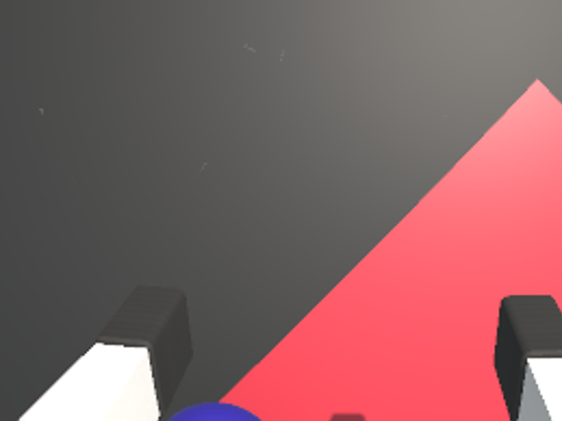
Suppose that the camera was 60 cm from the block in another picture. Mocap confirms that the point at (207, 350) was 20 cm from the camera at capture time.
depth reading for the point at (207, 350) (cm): 20
